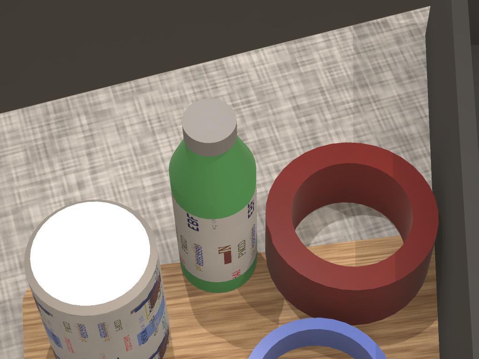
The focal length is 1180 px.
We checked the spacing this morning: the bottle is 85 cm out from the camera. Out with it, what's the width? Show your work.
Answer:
Depth = 85.0 cm (your figure)
Endpoints: (172, 200), (256, 190)
Size in the image = √((256 − 172)² + (200 − 190)²) = 85 px
Physical size = depth × size in the image / focal length = 85.0 × 85 / 1180 = 6.1 cm
